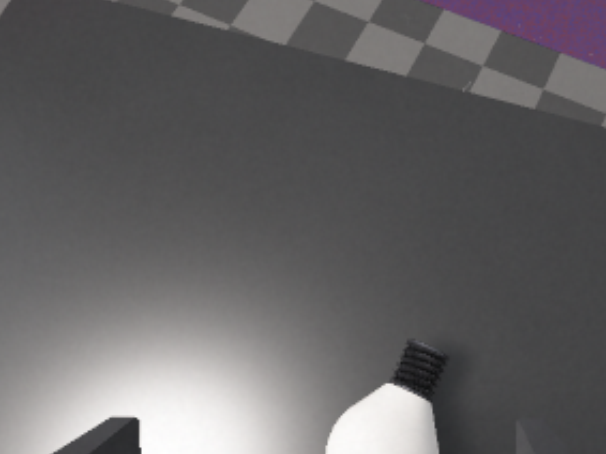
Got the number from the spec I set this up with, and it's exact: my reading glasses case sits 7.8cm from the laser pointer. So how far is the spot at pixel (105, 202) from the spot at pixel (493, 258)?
16.9cm
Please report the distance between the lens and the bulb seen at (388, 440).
18.9cm
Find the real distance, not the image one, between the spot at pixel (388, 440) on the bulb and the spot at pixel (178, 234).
12.8cm
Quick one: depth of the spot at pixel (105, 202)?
28cm
